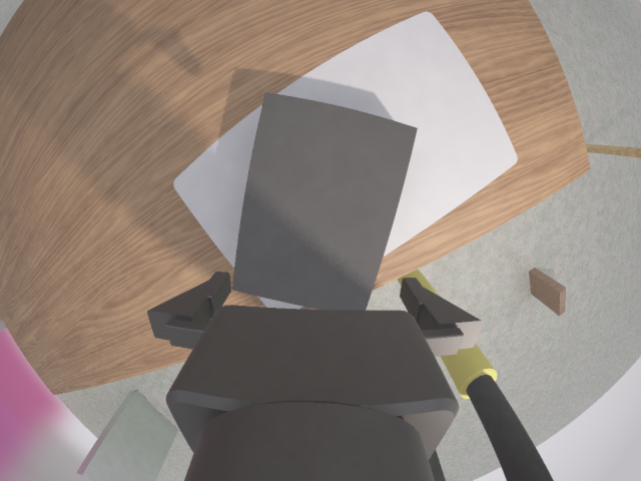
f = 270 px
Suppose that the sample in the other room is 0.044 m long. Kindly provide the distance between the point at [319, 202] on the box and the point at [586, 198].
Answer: 2.122 m
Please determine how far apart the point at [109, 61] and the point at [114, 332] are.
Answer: 0.524 m
